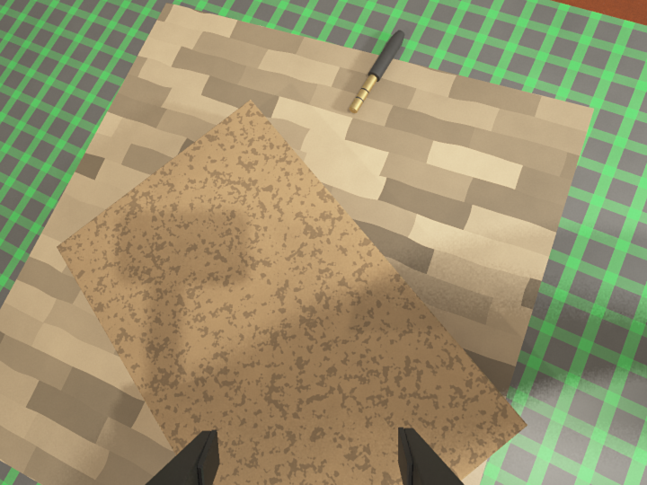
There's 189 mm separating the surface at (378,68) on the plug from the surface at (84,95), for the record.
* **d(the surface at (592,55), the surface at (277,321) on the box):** 223 mm
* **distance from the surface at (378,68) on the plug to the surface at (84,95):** 189 mm
